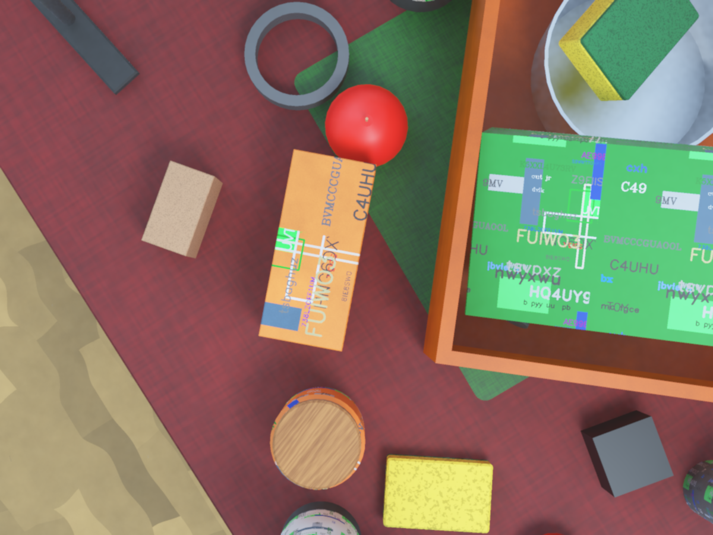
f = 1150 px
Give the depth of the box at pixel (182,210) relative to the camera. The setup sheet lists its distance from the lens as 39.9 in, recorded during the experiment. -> 39.9 in
